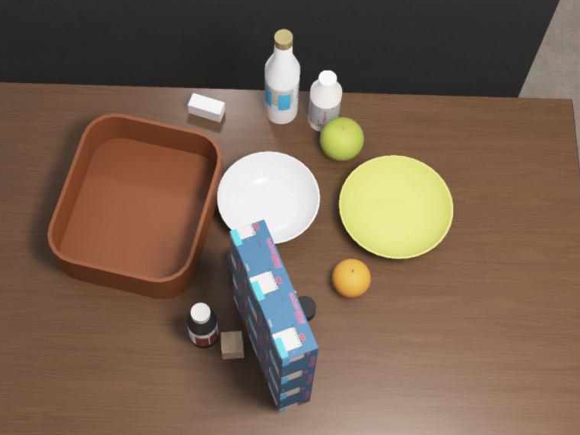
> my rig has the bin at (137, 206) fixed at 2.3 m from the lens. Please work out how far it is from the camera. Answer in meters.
2.3 m.
